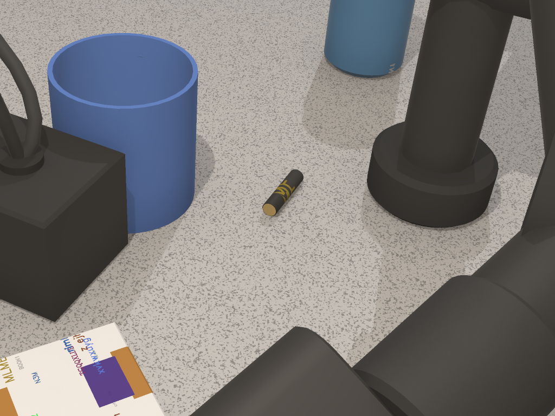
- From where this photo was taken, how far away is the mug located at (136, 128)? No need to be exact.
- 49 centimeters
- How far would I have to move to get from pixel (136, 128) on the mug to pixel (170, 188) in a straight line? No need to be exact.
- 6 centimeters
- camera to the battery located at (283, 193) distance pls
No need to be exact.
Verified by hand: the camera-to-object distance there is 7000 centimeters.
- About 57 centimeters, going by the photo. Is 7000 centimeters a typo?
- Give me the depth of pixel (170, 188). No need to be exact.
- 53 centimeters
